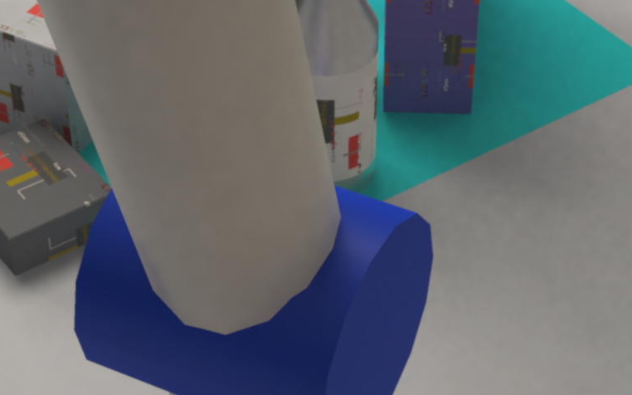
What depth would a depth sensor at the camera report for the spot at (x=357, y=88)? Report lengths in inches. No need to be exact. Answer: Close to 36 in.
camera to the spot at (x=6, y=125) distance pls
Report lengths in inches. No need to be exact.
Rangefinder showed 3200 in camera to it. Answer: Roughly 40 in. The 3200 in figure must have the wrong number or unit.
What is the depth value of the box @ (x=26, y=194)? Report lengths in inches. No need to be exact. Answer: 37 in from the camera.
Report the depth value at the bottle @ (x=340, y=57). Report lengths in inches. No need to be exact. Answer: It's roughly 36 in from the lens.
